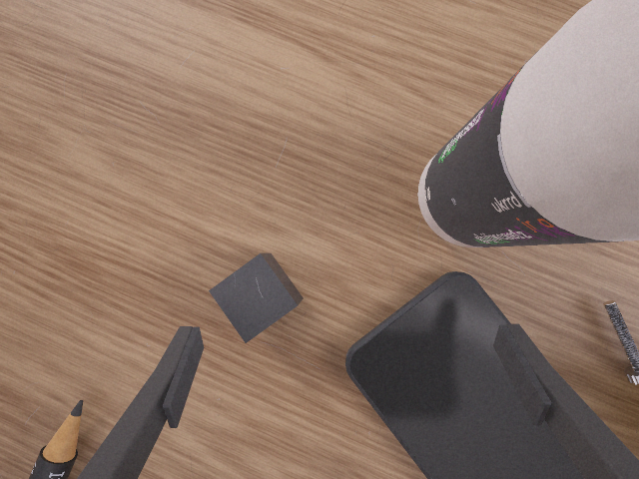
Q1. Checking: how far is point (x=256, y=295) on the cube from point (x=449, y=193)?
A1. Between point (x=256, y=295) on the cube and point (x=449, y=193), the distance is 8.5 cm.

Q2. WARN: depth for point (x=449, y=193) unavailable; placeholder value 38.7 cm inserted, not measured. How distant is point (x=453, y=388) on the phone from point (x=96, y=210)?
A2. As the crow flies, point (x=453, y=388) on the phone to point (x=96, y=210) is 18.9 cm.

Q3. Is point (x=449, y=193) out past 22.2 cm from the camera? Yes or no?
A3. no

